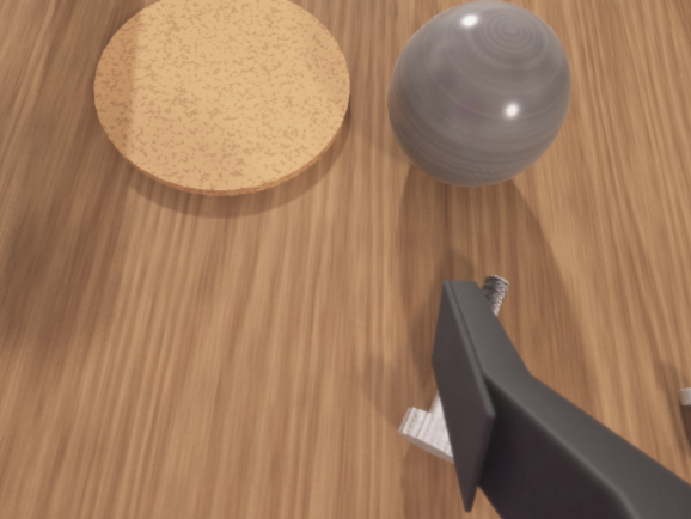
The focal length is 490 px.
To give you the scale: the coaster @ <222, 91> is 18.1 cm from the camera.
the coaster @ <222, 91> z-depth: 18.1 cm
